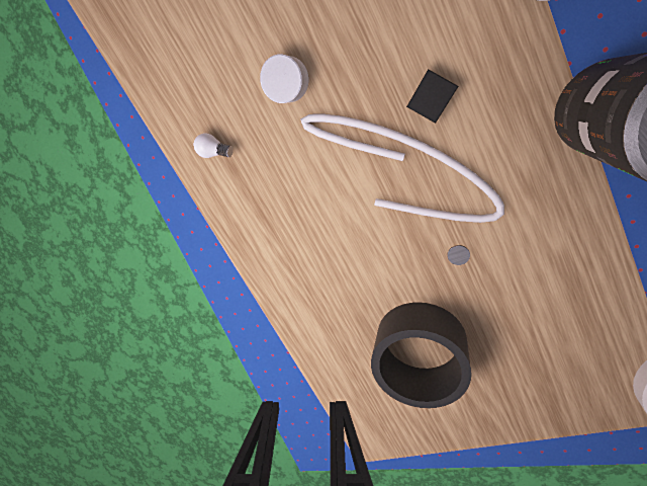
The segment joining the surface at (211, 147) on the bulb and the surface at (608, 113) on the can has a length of 30.1 centimetres.
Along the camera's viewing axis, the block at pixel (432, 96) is 28.4 centimetres out.
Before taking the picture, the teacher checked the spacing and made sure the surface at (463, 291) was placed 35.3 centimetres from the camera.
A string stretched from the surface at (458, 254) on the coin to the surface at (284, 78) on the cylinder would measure 22 centimetres.
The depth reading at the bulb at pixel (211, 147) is 34.6 centimetres.
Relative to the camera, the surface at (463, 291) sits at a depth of 35.3 centimetres.
